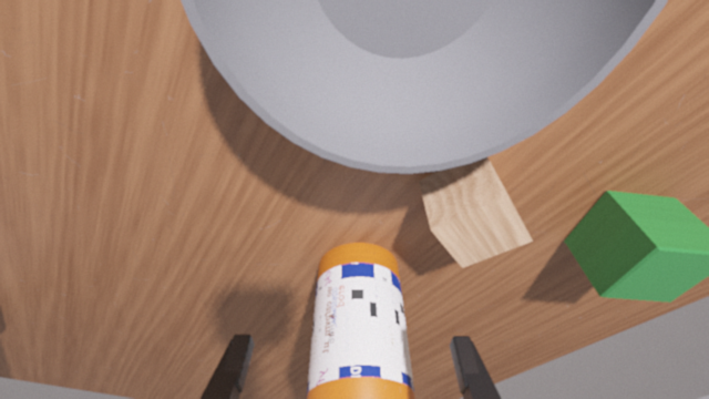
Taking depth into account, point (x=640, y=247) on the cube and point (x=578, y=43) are 4 inches apart.
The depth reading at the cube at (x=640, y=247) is 6 inches.
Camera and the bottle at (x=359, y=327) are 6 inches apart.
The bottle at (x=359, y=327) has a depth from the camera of 6 inches.
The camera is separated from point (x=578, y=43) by 4 inches.
